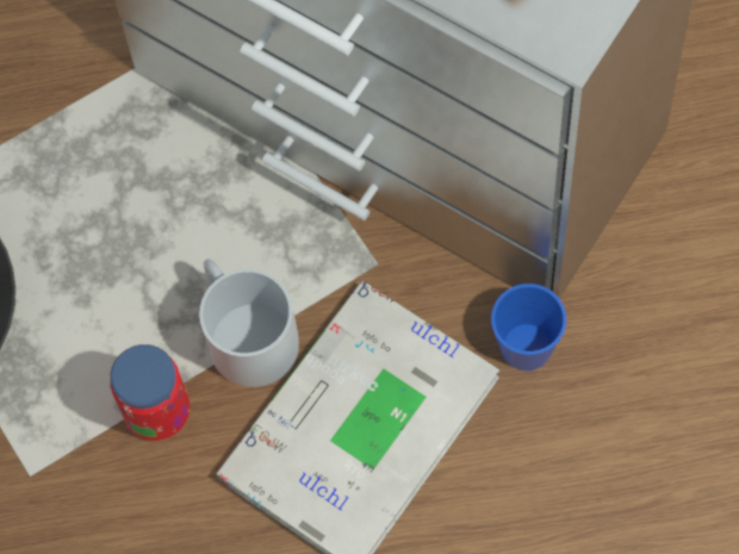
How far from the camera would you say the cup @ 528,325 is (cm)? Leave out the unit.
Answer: 221
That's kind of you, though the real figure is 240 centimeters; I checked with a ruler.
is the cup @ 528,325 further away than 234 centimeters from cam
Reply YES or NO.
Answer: YES
